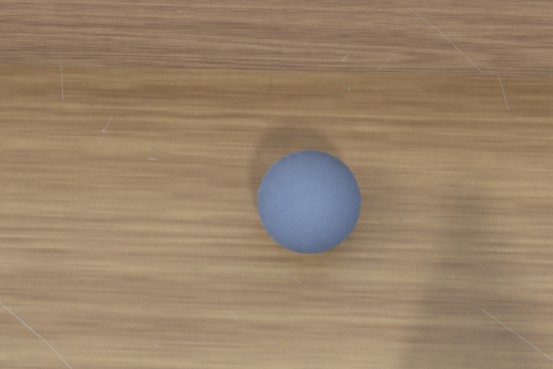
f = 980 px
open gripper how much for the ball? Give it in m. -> 0.065
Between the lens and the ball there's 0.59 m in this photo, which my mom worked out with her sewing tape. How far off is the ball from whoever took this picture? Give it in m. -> 0.59
